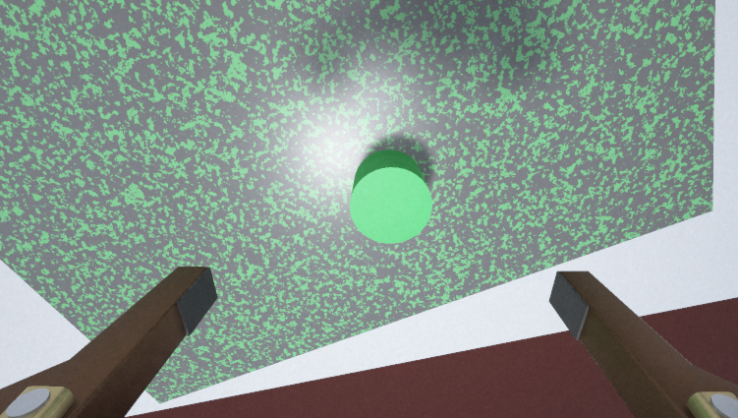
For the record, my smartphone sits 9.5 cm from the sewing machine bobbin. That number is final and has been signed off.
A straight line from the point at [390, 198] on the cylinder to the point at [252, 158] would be 11 cm long.
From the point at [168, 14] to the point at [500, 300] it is 32.7 cm.
